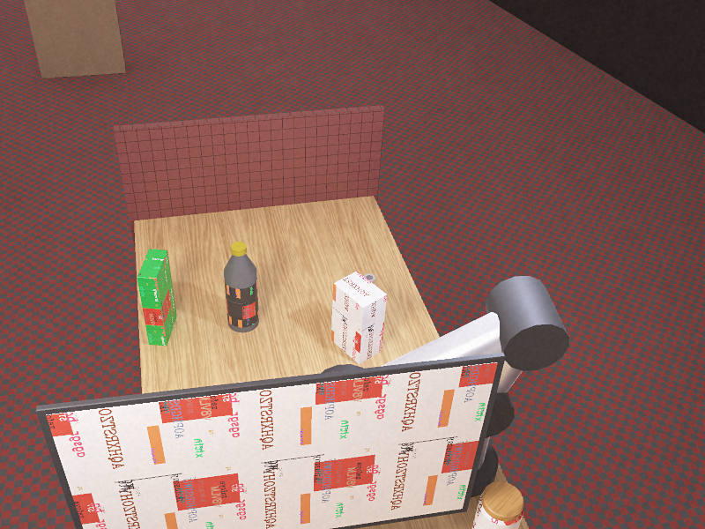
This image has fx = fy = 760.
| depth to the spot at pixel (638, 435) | 241.6 cm |
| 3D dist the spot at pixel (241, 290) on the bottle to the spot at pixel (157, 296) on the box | 16.1 cm |
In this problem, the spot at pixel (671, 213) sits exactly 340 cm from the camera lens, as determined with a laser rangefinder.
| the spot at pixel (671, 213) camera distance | 340 cm |
